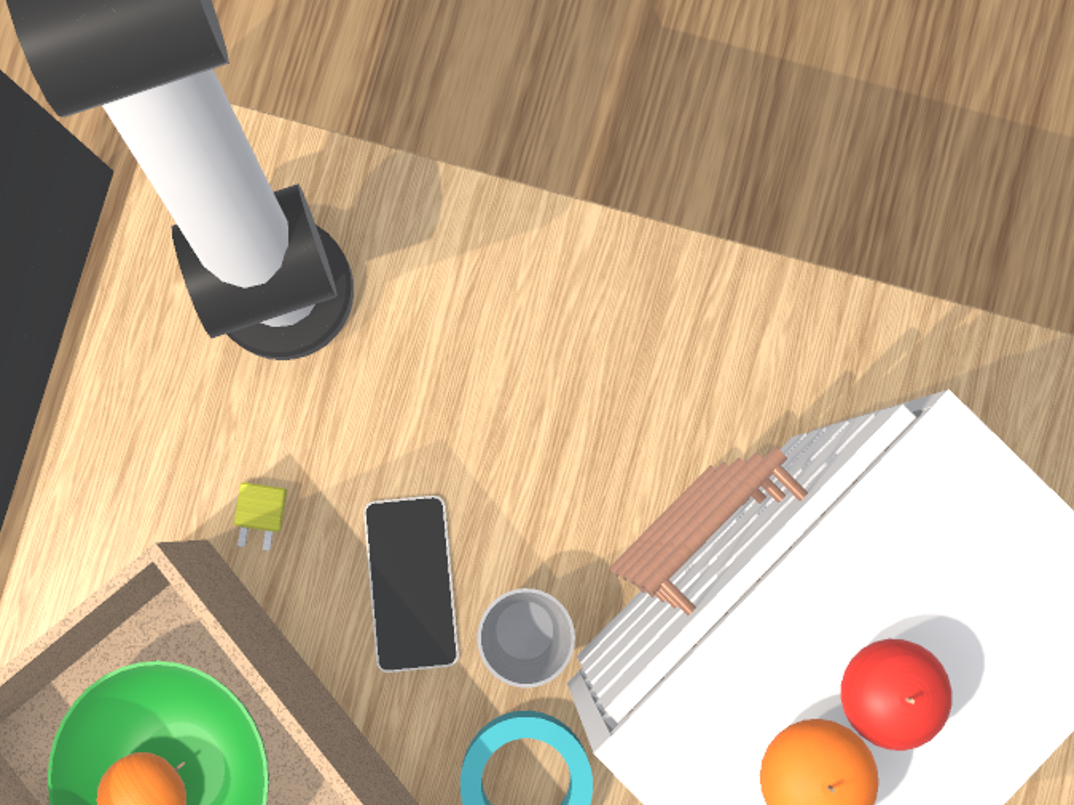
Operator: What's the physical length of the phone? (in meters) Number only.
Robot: 0.15
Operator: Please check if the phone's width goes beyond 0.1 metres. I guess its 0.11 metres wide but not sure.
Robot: No.
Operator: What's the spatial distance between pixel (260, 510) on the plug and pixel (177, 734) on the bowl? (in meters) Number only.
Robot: 0.2
